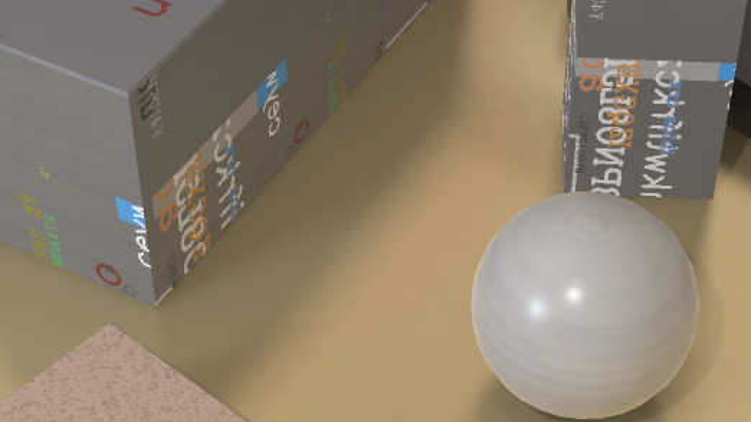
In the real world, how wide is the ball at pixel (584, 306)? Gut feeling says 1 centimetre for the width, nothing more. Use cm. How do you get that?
Depth ≈ 44.5 cm
Endpoints: (472, 305), (698, 305)
Span in pixels = 698 − 472 = 226 px
Focal length ≈ 1820 px
Actual span = depth × span in pixels / focal length = 44.5 × 226 / 1820 = 5.5 cm
